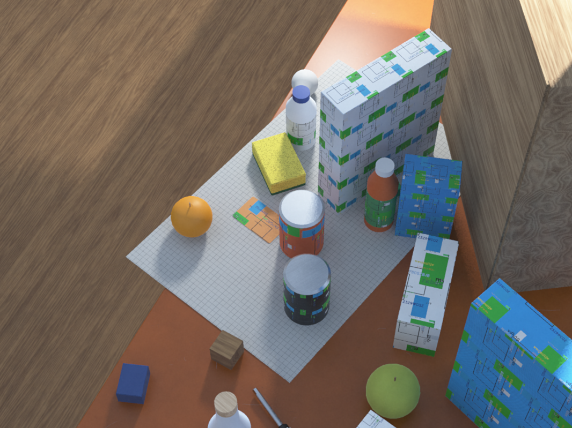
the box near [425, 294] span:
0.18 m
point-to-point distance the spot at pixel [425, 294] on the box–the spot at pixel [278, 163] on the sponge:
0.38 m
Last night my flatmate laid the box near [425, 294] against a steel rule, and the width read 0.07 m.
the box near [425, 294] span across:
0.07 m
